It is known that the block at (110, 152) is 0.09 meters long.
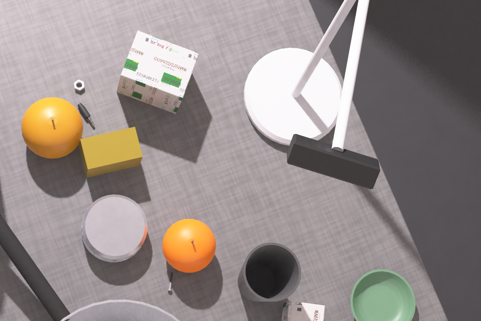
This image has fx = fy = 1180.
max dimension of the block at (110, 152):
0.09 meters
